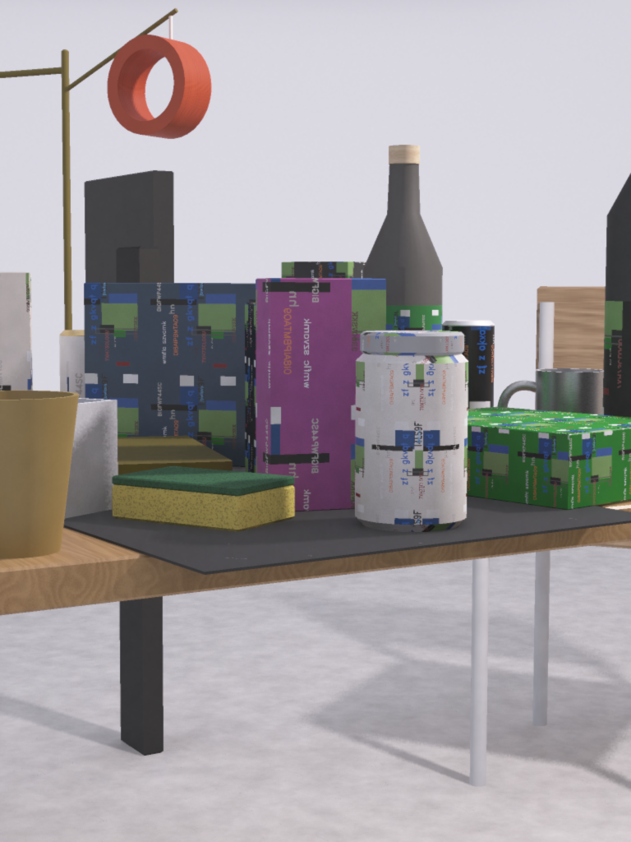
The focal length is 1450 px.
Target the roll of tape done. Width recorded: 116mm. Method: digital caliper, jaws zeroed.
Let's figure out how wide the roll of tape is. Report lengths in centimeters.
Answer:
11.6 cm
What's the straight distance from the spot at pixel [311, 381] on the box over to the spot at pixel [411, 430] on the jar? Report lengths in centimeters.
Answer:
about 12.1 cm
